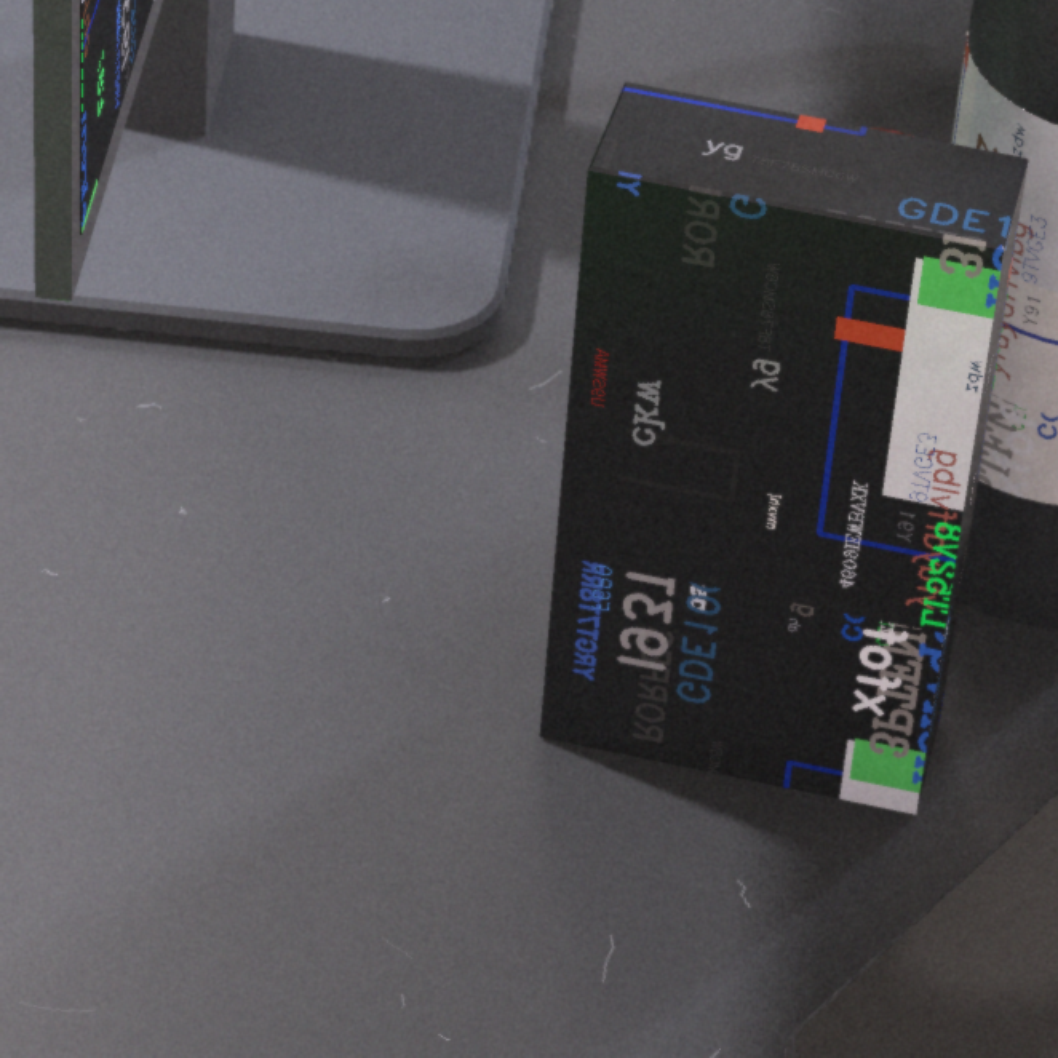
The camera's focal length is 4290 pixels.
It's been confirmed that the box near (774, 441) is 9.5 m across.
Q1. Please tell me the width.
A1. That 9.5 m doesn't fit this picture. I'd estimate 9.5 cm.

